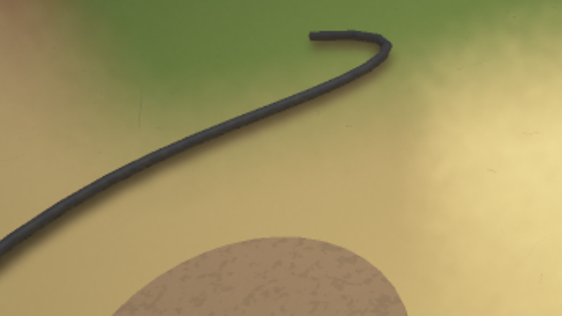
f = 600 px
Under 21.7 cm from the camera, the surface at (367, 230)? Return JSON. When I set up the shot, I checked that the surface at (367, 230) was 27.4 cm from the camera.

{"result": false}

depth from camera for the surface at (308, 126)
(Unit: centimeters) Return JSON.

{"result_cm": 36.4}

